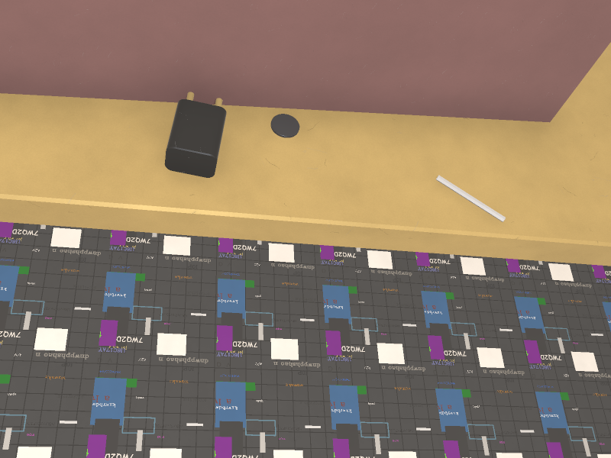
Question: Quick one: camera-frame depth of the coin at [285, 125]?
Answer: 50.2 cm.

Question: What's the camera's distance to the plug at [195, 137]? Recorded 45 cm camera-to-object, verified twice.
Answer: 45 cm.

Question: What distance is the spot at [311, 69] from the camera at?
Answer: 48.2 cm.

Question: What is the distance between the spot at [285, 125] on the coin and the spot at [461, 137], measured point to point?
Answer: 13.2 cm.

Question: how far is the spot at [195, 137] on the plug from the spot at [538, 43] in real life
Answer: 23.5 cm.

